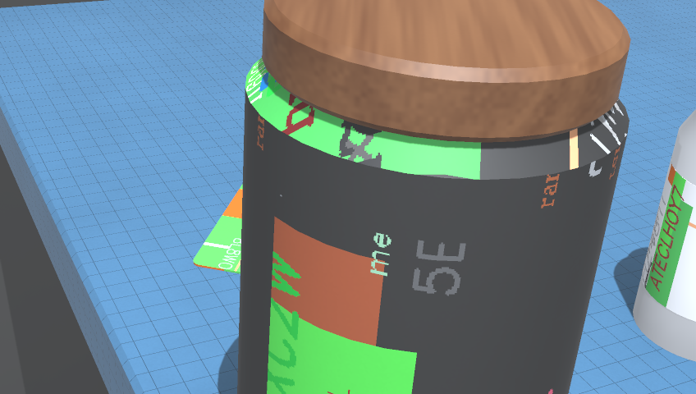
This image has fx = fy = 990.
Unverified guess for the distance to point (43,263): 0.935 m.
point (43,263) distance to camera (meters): 0.681
